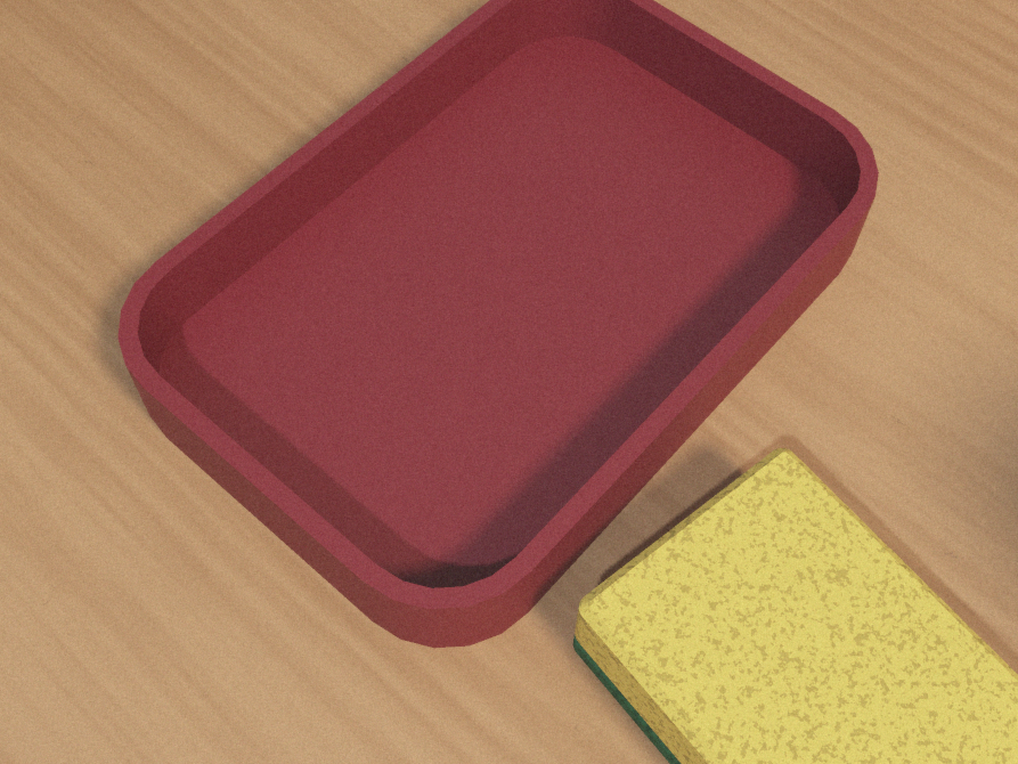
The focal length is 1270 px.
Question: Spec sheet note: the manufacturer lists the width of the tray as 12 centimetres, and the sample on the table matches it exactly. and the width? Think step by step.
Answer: Real span ≈ 12.0 cm (as stated)
There's nothing to calculate: the width is 12.0 cm.
